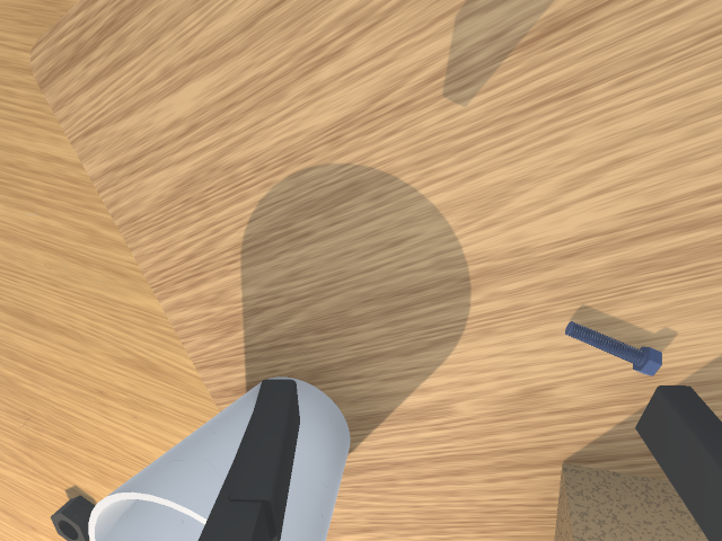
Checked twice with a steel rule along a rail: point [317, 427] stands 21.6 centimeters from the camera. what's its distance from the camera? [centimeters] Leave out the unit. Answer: 21.6
